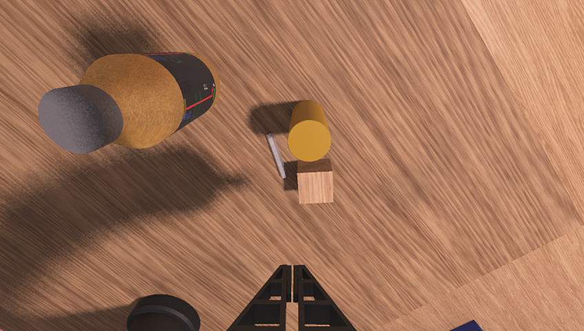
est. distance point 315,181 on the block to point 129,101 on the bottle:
159 mm
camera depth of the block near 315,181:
253 mm
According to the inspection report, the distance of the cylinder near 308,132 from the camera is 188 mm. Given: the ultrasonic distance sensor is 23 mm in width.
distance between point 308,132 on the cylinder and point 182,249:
233 mm
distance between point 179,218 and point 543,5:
1045 mm
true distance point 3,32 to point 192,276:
302 mm
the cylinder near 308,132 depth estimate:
188 mm
